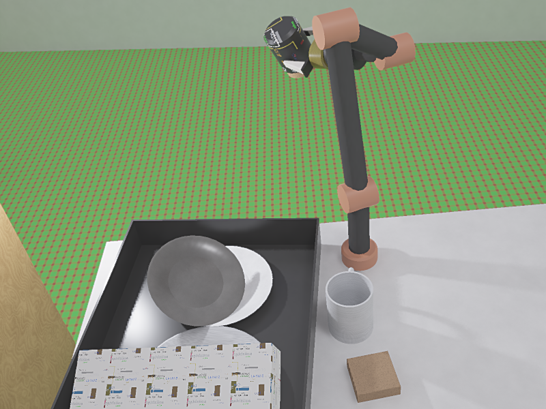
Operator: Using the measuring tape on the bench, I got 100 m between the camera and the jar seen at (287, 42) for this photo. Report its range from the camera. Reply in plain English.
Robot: 100 m can't be right. It looks like about 1.159 m.
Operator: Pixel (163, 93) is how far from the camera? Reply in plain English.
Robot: It's about 3.335 m away.
